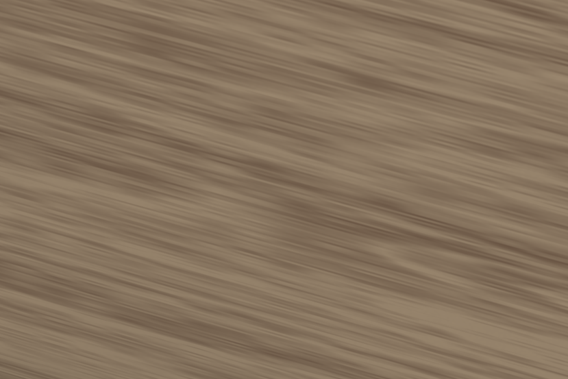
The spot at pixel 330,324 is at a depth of 0.33 metres.
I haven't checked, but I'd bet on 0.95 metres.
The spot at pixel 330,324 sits 0.33 metres from the camera.
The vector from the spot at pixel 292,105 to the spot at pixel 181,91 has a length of 0.02 metres.
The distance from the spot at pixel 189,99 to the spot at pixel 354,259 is 0.05 metres.
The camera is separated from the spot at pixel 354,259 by 0.32 metres.
